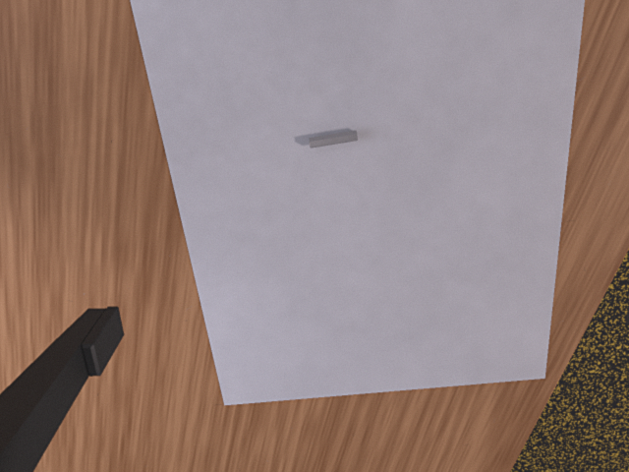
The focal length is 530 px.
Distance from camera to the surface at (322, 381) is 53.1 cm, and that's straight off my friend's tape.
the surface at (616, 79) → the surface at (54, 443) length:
63.7 cm.
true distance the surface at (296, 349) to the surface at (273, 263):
9.8 cm.
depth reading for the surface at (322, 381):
53.1 cm.
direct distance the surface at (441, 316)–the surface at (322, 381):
13.6 cm.
